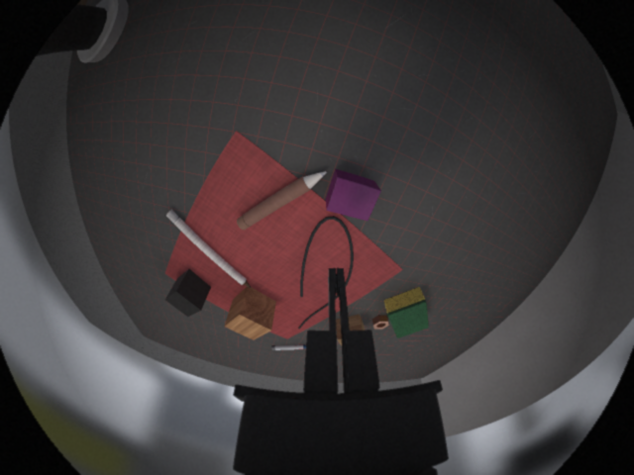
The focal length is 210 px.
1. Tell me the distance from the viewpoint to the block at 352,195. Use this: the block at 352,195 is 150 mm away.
150 mm.
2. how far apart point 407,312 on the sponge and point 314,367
207 mm.
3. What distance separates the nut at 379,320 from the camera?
272 mm.
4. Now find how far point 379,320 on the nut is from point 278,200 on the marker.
219 mm.
